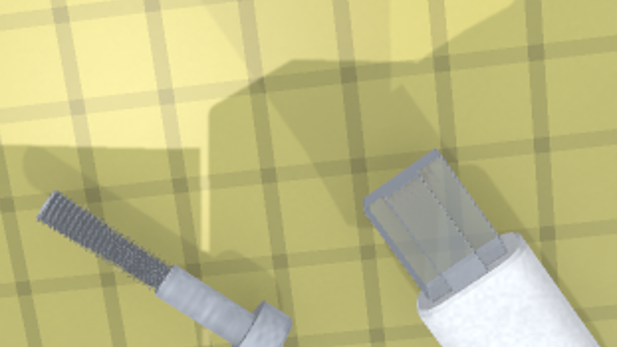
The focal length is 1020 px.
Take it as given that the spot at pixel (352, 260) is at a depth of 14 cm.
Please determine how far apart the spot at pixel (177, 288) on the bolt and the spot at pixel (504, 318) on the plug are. roughly 4.3 cm
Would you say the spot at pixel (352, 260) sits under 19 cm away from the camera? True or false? true
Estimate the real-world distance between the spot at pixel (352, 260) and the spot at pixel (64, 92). roughly 4.5 cm
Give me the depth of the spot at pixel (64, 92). roughly 13.7 cm
